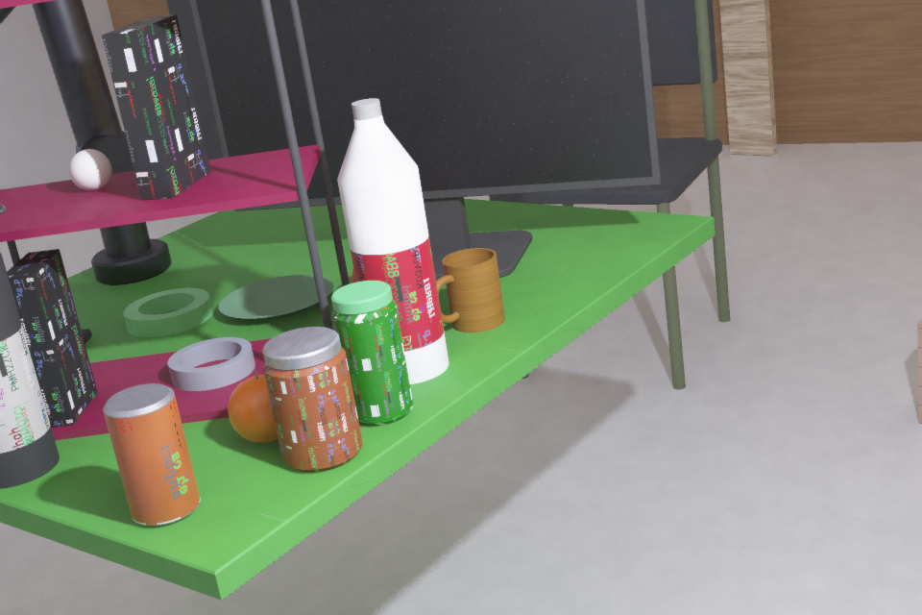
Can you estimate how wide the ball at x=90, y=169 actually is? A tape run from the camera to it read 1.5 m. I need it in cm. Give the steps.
Distance ~ 150.0 cm (as stated)
Opposite edges: (69, 170), (110, 170)
Apparent size = 110 - 69 = 41 px
Focal length ~ 1300 px
Real size = distance * apparent size / focal length = 150.0 * 41 / 1300 = 4.7 cm
